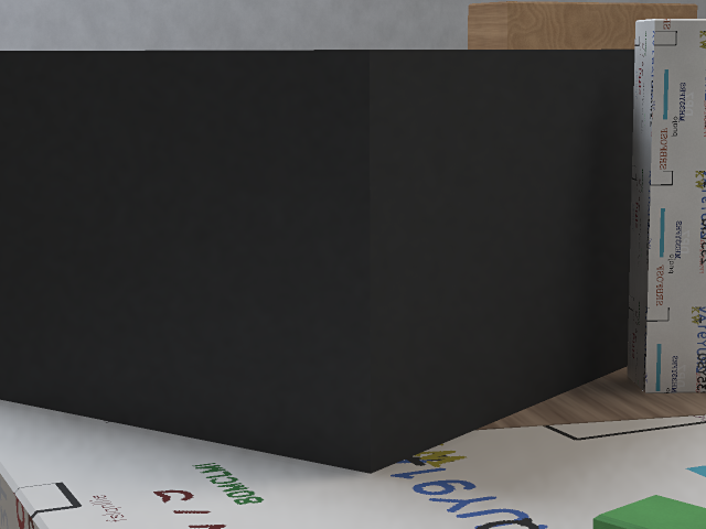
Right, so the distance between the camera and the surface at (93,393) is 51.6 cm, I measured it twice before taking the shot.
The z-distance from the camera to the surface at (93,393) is 51.6 cm.
